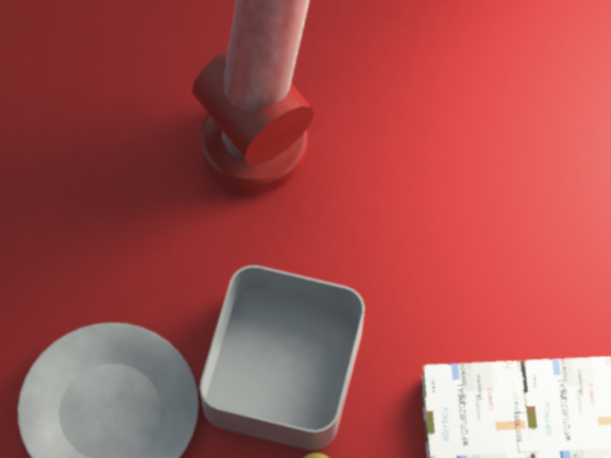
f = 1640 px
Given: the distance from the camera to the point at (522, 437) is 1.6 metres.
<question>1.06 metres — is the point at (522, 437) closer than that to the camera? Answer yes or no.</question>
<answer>No</answer>
